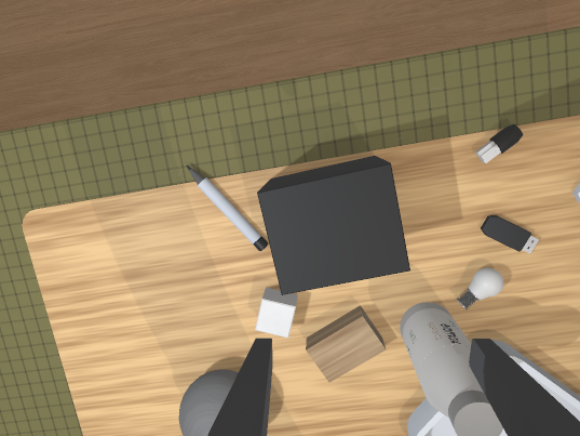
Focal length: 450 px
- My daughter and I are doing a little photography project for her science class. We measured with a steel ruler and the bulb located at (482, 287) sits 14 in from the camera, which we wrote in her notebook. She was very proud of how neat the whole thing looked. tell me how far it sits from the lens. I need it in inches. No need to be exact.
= 14
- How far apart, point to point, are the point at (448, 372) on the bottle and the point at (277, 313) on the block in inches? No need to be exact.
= 5
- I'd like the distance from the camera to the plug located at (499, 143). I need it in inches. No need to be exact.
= 13
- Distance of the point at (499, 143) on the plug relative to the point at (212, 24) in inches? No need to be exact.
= 39
